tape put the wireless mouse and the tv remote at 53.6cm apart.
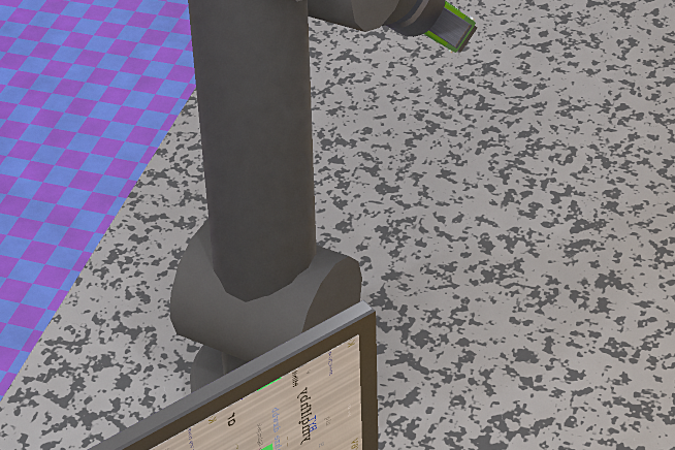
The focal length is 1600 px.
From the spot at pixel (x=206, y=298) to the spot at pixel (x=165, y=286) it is 21.2cm.
